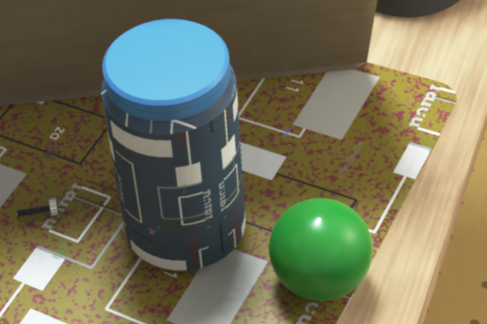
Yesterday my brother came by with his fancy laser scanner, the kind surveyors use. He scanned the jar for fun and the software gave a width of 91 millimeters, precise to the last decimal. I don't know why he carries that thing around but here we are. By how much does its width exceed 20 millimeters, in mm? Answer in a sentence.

Going by the figure you gave, it's 71 millimeters.

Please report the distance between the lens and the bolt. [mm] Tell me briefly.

Depth: 1017 millimeters.

